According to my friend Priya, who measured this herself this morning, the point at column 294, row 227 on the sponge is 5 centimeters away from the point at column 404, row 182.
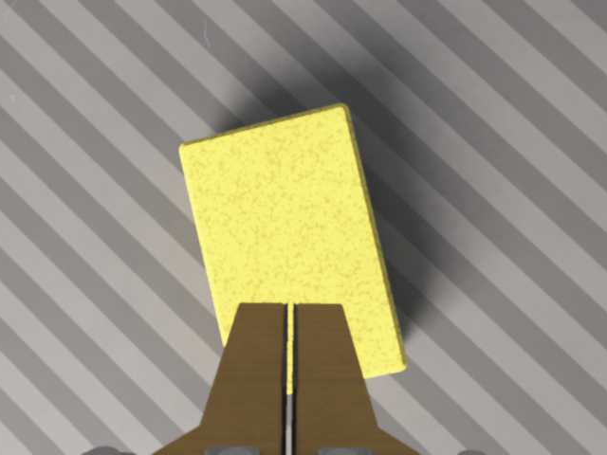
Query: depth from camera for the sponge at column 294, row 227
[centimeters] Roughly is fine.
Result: 19 centimeters.
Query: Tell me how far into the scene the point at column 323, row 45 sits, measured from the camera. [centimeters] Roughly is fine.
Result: 22 centimeters.
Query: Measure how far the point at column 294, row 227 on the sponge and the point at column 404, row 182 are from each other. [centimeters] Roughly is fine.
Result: 5 centimeters.
